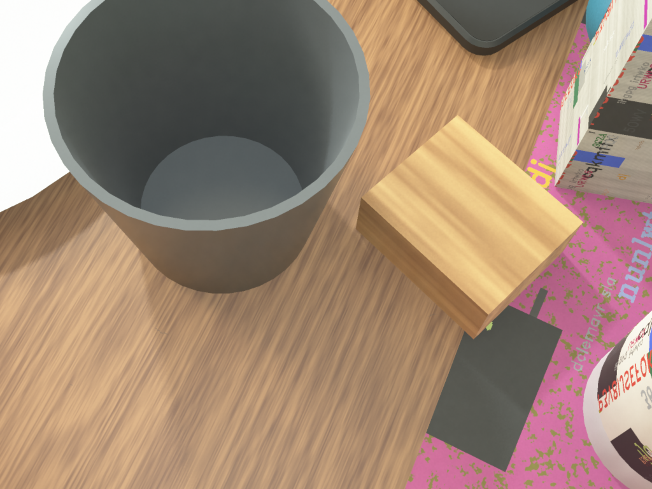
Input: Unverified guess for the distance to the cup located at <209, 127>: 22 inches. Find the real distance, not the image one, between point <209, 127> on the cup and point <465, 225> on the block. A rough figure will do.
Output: 4 inches
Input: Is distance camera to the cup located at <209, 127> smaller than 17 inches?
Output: yes
